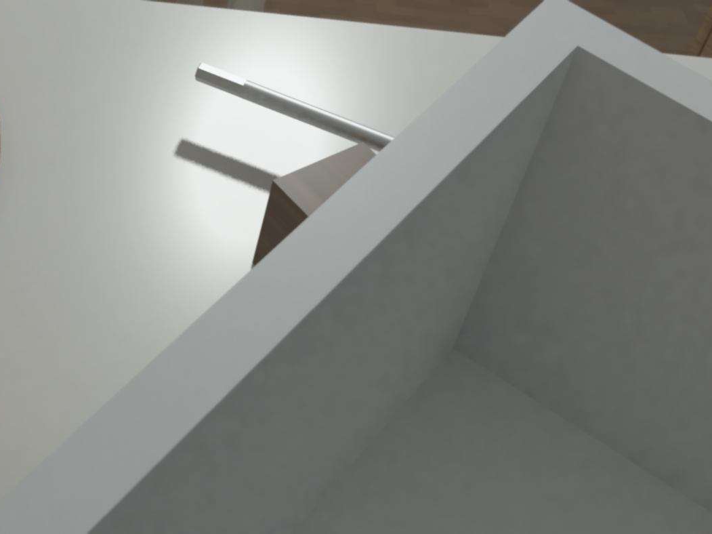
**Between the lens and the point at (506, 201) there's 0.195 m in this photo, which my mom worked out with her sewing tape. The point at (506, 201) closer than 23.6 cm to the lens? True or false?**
true

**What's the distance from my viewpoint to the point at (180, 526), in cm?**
about 14.4 cm

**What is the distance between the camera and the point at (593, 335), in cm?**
about 20.4 cm

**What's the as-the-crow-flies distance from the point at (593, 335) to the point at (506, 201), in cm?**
about 2.4 cm

